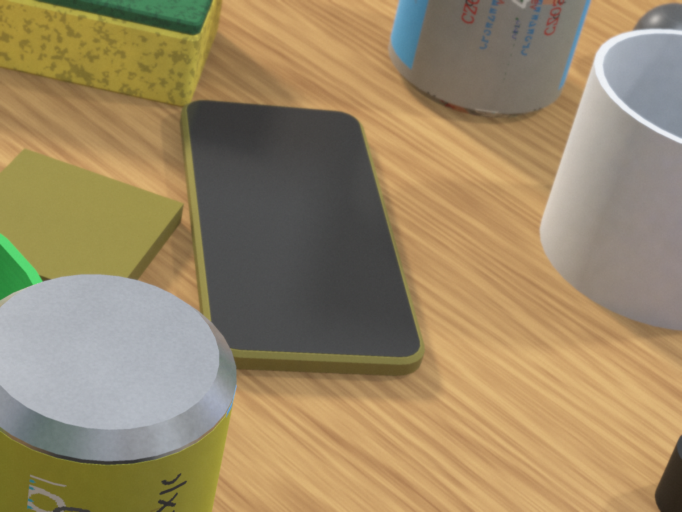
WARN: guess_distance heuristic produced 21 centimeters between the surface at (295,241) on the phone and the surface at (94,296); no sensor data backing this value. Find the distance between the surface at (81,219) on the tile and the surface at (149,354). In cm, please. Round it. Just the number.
25

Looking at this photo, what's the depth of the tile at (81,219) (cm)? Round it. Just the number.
53

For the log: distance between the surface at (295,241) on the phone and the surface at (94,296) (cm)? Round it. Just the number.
24

